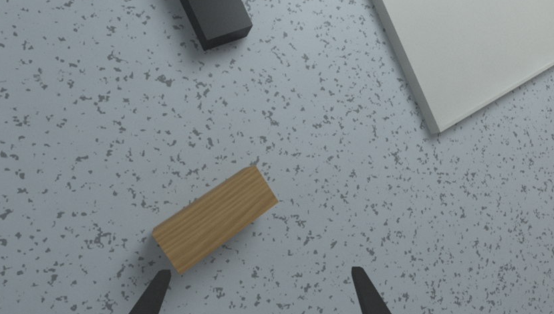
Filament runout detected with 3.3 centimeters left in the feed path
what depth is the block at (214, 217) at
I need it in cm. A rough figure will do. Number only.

22

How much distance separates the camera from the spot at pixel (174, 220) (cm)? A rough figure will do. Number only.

21

